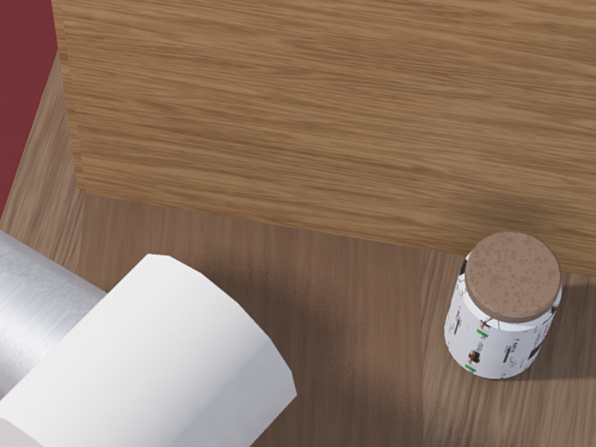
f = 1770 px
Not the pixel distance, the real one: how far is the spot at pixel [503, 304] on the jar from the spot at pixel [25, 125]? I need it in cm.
112.8 centimetres

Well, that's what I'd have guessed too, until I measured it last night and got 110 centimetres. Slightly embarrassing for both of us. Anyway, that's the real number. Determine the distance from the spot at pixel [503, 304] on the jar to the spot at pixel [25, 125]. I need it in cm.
110 centimetres

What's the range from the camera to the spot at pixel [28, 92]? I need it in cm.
226.4 centimetres

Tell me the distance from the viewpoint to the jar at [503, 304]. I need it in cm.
127.7 centimetres

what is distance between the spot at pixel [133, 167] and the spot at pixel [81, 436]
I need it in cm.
71.5 centimetres

